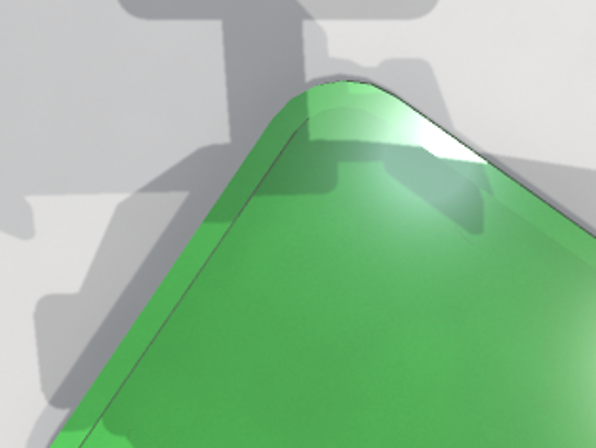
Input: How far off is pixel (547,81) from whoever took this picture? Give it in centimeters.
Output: 22.7
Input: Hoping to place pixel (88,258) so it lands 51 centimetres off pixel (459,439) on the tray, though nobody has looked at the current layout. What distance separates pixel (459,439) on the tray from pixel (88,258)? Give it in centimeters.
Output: 10.3
